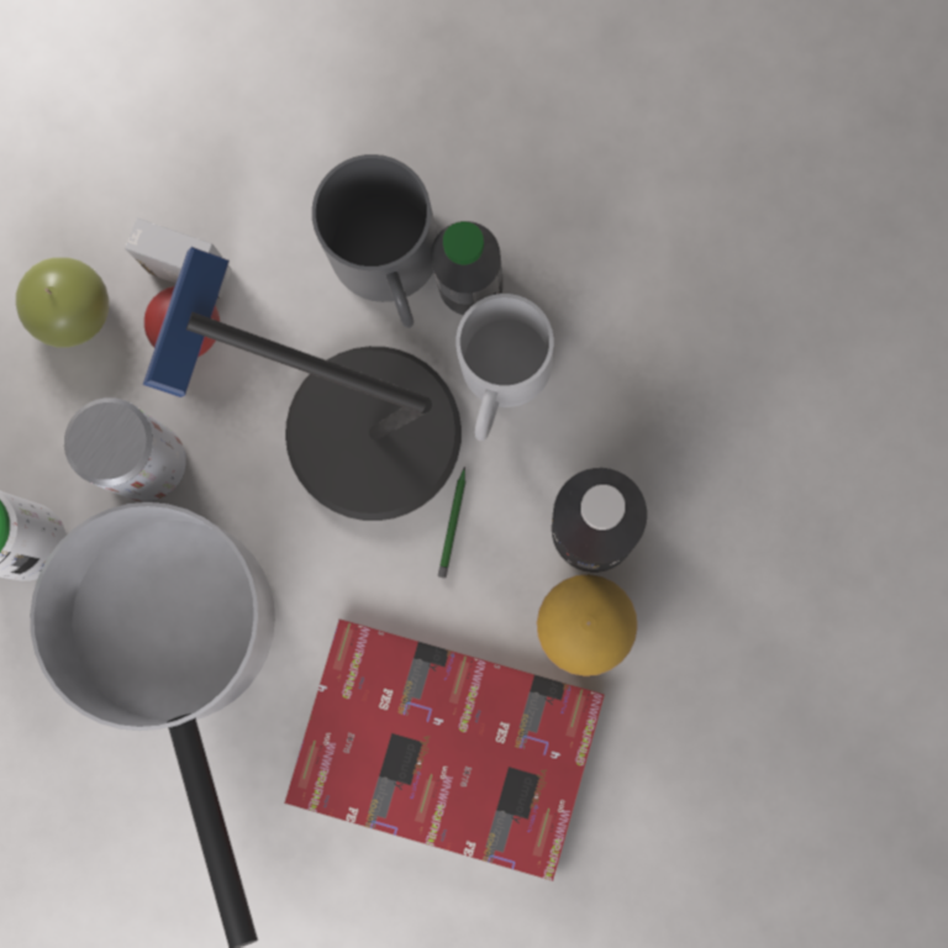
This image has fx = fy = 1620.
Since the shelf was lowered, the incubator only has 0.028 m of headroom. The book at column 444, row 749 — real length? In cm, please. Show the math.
Depth ~ 126.9 cm
Edge pixels: (311, 711), (578, 787)
Size in the image = sqrt((578 - 311)**2 + (787 - 711)**2) = 278 px
Real size = depth * size in the image / focal length = 126.9 * 278 / 1620 = 21.8 cm
